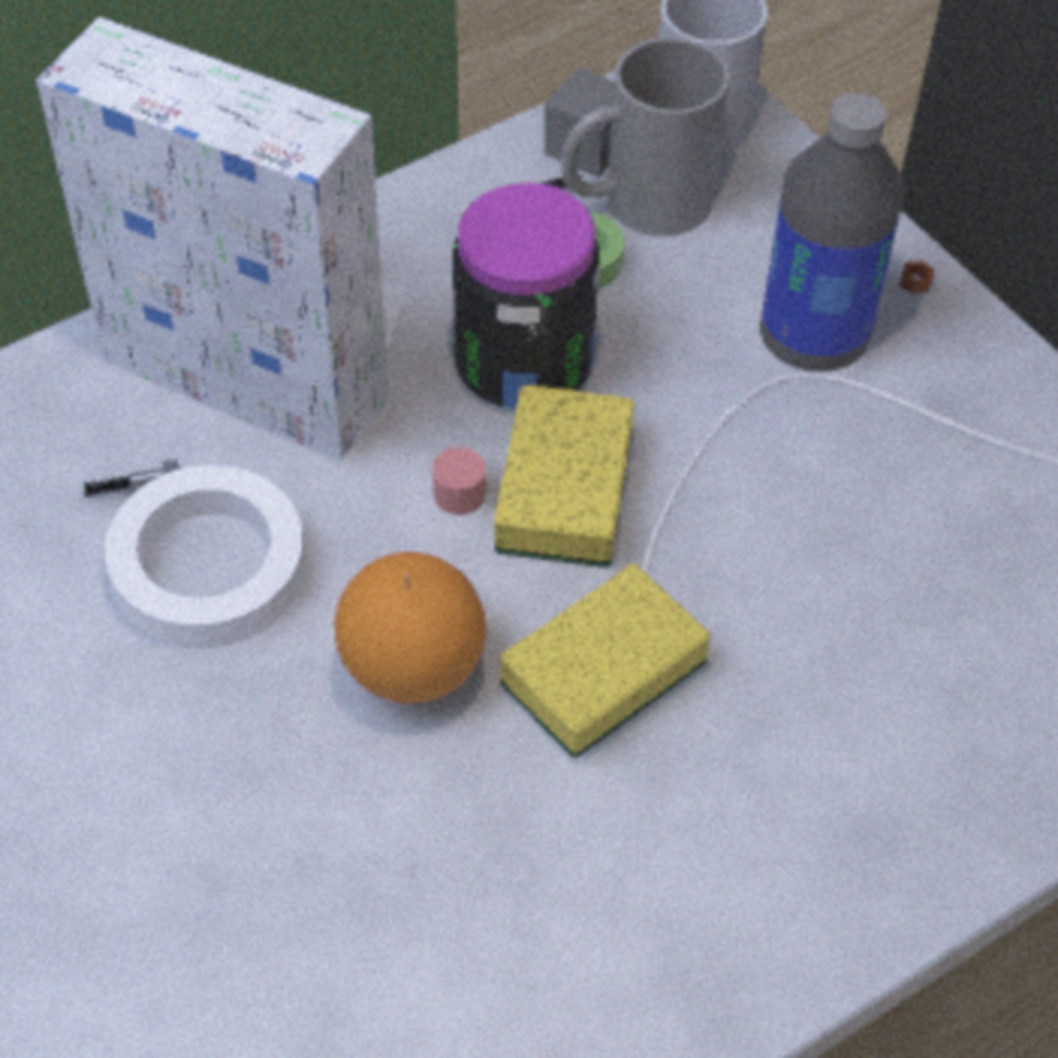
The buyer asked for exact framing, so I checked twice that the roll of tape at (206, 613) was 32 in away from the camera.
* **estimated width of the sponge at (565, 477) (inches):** 2
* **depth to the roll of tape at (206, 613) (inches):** 32
